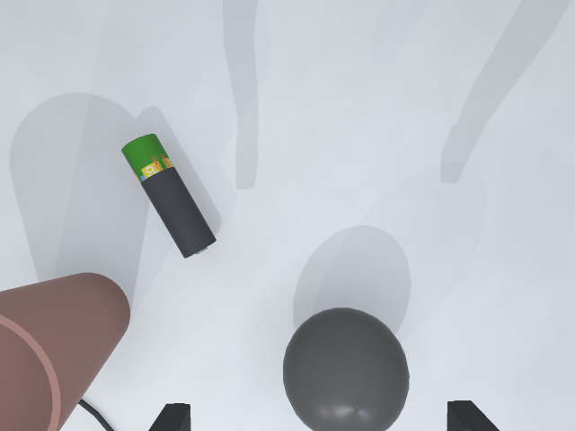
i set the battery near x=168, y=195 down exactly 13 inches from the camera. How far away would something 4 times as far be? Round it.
It works out to 52 inches.

